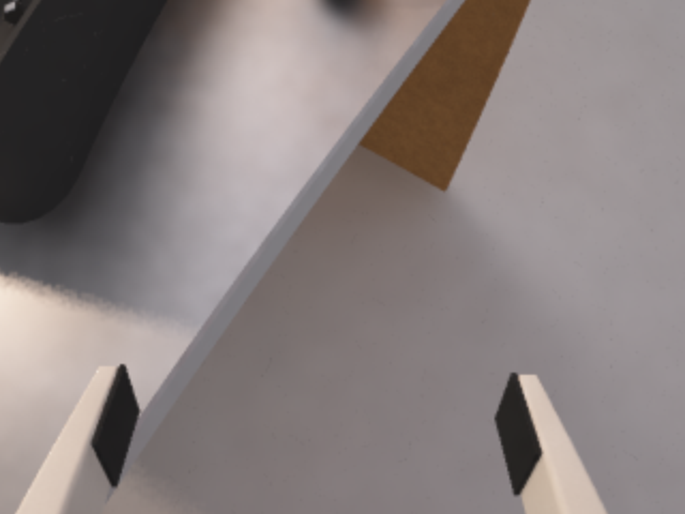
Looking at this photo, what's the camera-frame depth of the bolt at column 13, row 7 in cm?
26 cm
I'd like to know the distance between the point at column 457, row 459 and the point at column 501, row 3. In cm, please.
79.8 cm
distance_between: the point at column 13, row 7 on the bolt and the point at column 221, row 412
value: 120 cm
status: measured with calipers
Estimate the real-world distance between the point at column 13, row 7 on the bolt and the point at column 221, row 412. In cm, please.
120 cm
